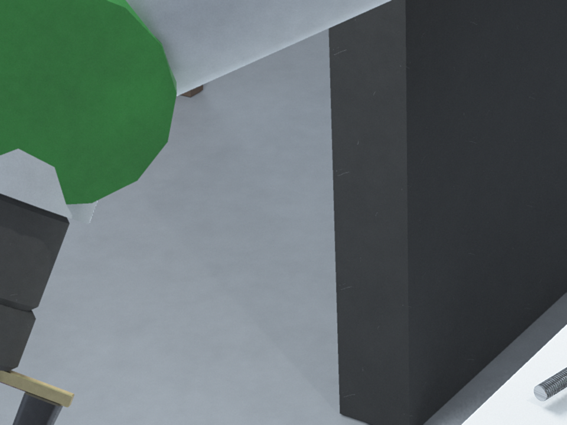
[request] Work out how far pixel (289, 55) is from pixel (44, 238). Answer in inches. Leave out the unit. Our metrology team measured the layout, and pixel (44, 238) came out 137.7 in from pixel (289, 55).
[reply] 137.7
